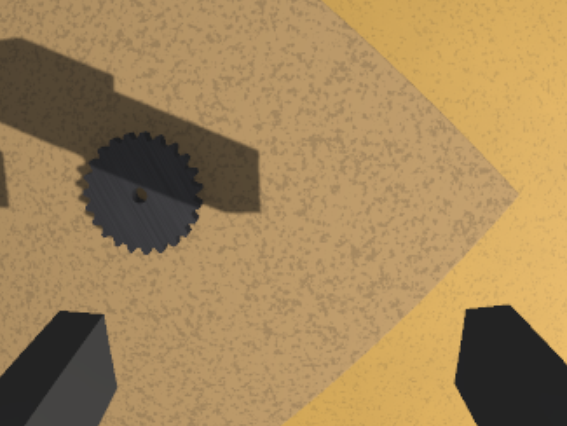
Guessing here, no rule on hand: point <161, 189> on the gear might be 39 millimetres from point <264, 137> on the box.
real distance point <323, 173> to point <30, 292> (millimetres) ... 152
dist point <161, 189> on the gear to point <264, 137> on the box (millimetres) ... 47
